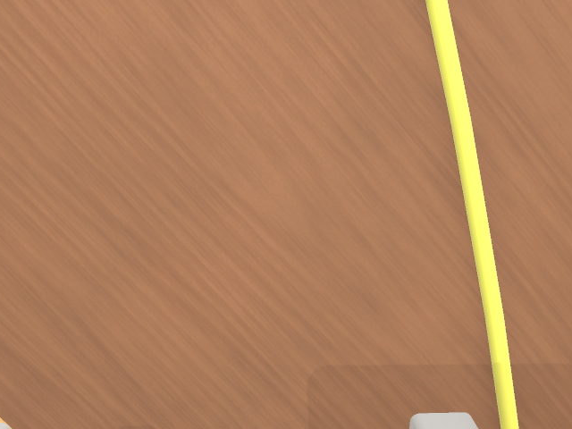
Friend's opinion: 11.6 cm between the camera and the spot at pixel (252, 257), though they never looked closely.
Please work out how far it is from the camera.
15 cm

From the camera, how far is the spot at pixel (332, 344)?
15.7 cm

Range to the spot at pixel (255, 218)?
14.8 cm

